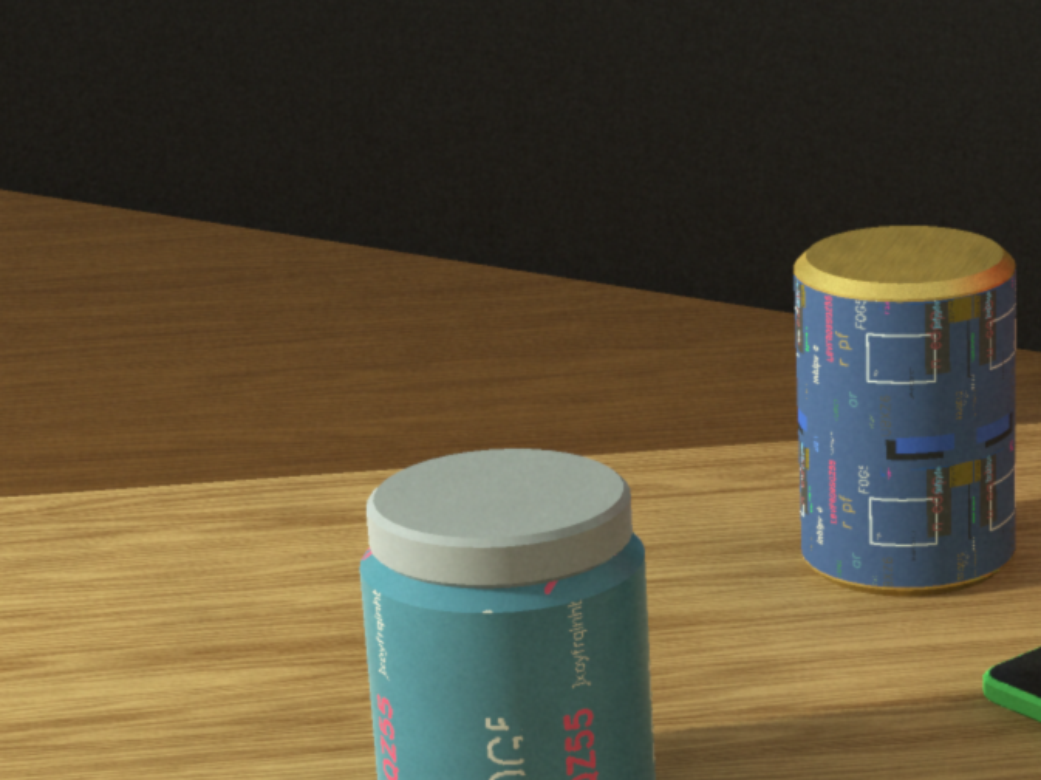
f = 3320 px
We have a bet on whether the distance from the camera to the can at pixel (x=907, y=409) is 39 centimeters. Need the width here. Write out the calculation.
Distance from the camera ≈ 111.2 cm
Edge pixels: (798, 411), (1015, 411)
Size in pixels = 1015 − 798 = 217 px
True size = distance from the camera × size in pixels / focal length = 111.2 × 217 / 3320 = 7.3 cm
